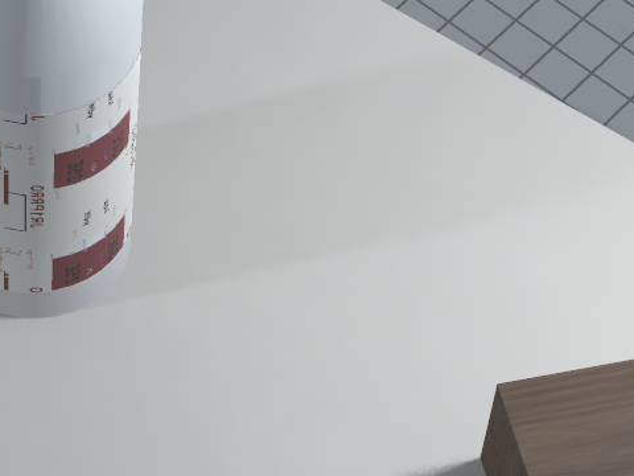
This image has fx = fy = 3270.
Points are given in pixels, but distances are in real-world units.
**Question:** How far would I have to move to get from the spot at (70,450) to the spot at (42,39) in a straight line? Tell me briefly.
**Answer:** About 0.154 m apart.

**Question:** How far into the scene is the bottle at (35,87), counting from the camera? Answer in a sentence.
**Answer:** Its depth is about 0.973 m.

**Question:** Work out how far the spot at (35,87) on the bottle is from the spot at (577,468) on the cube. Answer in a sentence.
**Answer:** I'd say 0.204 m.

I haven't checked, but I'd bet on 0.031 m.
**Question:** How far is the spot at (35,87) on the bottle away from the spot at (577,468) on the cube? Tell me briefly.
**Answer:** approx 0.204 m

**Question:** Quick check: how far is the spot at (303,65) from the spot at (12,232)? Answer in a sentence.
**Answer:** My estimate is 0.154 m.

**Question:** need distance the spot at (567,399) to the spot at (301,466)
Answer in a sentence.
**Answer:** That's roughly 0.091 m.

